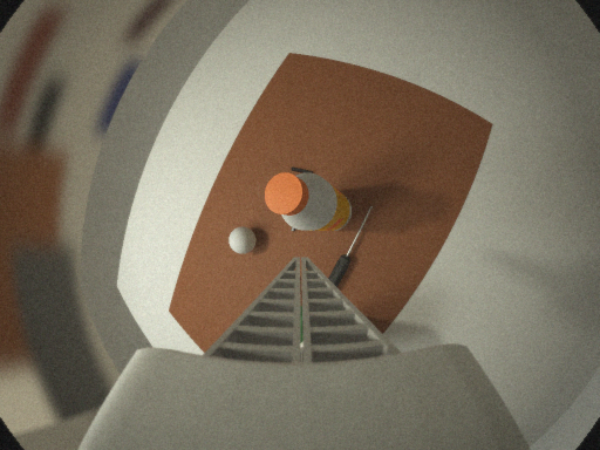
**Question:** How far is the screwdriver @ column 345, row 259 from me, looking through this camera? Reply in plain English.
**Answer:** Measured from the camera, the screwdriver @ column 345, row 259 is 26.3cm away.

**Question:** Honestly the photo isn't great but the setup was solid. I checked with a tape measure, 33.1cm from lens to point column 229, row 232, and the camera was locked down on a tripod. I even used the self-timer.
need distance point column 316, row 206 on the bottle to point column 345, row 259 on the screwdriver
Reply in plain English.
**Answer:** As the crow flies, point column 316, row 206 on the bottle to point column 345, row 259 on the screwdriver is 10.7cm.

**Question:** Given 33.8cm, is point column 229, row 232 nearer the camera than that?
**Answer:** Yes

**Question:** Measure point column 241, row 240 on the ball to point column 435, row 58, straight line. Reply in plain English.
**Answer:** Measured point to point, point column 241, row 240 on the ball and point column 435, row 58 are 38.4cm apart.

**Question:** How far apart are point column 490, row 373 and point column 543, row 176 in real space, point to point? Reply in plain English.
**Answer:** The direct distance between point column 490, row 373 and point column 543, row 176 works out to 27.3cm.

